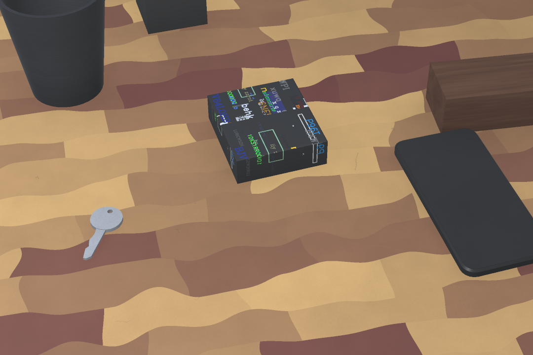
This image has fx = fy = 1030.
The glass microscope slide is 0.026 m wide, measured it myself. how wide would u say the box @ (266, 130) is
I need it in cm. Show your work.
Depth ≈ 81.9 cm
Endpoints: (219, 140), (315, 118)
Apparent span = √((315 - 219)² + (140 - 118)²) = 98 px
Physical span = depth · apparent span / focal length = 81.9 · 98 / 1030 = 7.8 cm
